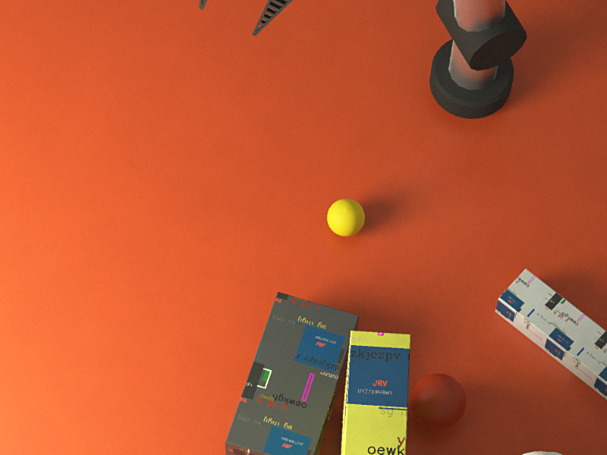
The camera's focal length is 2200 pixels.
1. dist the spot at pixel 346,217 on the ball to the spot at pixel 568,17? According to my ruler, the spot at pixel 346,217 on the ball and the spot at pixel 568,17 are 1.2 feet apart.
It comes to 1.2 feet.
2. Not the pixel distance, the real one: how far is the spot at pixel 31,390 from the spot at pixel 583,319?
I get 1.8 feet.
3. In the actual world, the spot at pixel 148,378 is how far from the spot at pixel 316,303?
I get 0.6 feet.
